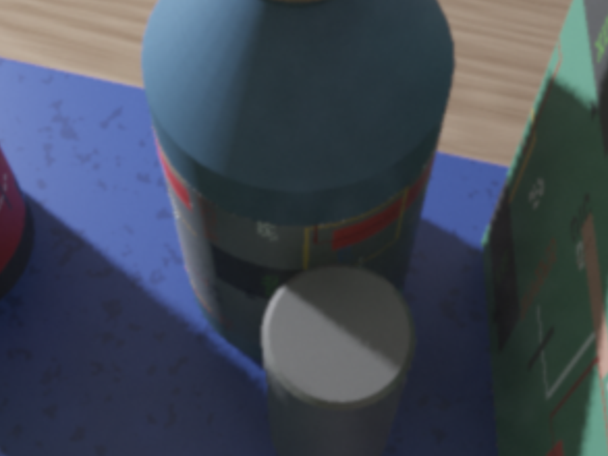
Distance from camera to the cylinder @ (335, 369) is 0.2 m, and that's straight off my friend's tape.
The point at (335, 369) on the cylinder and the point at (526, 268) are 0.054 m apart.
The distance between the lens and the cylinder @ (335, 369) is 0.2 m.
